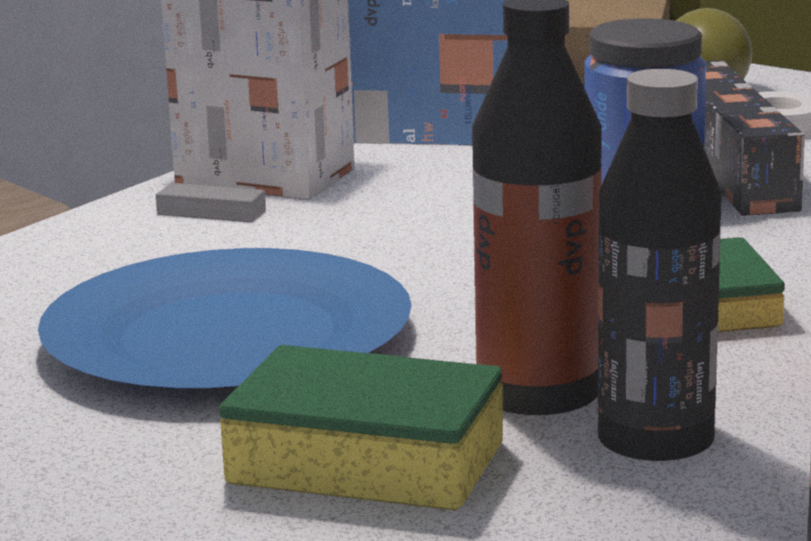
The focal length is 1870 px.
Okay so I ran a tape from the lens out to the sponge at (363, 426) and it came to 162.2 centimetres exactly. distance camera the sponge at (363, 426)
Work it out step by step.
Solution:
Distance ≈ 162.2 cm (given)
Answer: 162.2 cm
